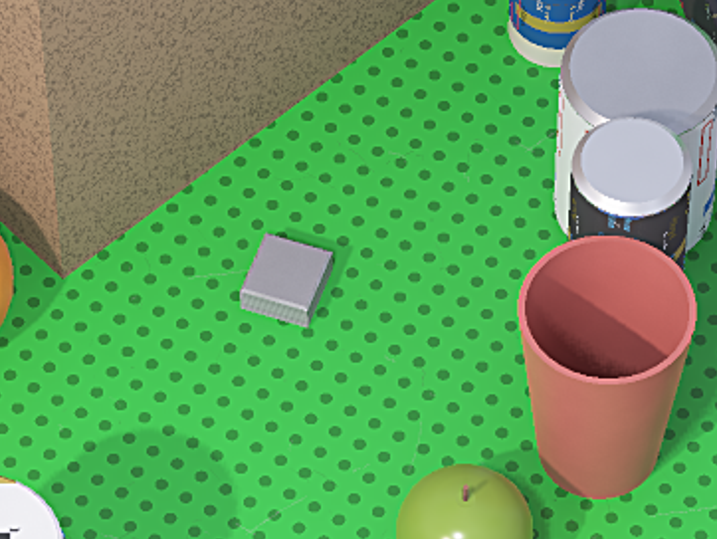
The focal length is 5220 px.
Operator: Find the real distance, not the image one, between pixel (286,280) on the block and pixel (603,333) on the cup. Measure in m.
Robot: roughly 0.16 m
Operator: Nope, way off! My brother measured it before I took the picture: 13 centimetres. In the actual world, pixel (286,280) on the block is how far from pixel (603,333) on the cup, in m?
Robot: It's 0.13 m, as stated.
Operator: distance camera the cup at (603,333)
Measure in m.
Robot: That's 1.96 m.
